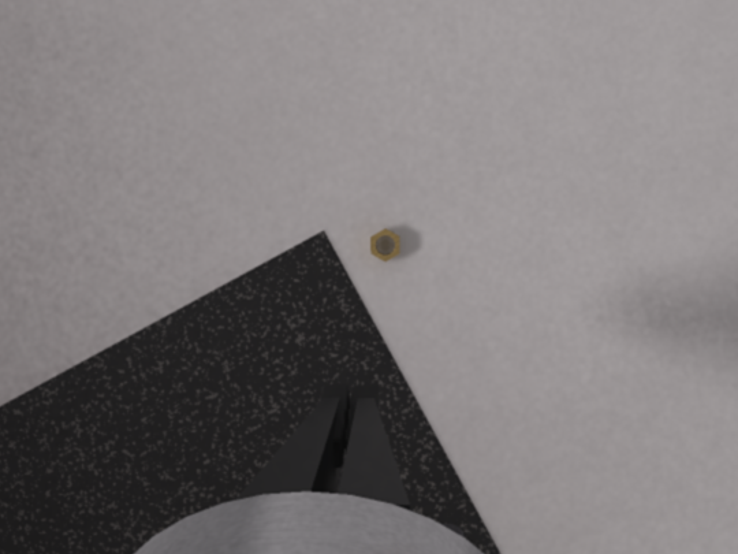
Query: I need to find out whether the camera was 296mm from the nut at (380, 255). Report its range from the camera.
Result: About 190mm.
